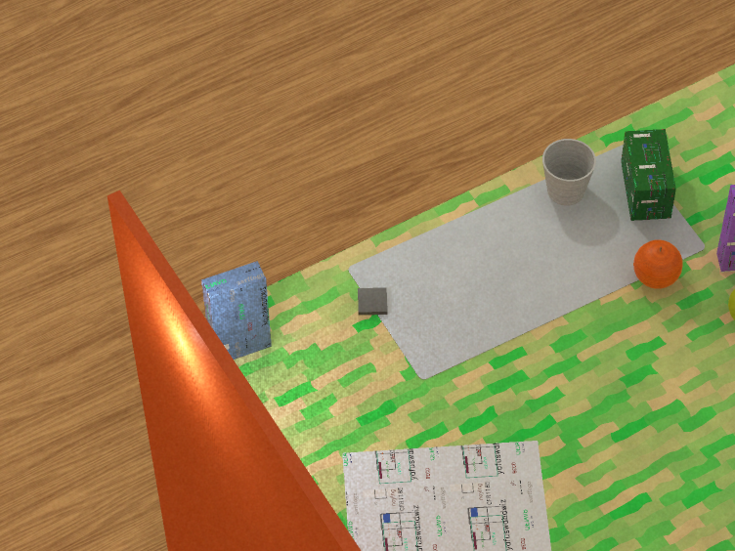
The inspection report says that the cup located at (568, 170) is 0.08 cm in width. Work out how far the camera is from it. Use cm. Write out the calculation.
0.08 cm can't be right, so I'll go by the picture.
Real size: about 7.8 cm
Endpoints: (544, 172), (592, 172)
Size in the image = 592 - 544 = 48 px
Focal length: about 2310 px
Depth = focal length * real size / size in the image = 2310 * 7.8 / 48 = 375.4 cm
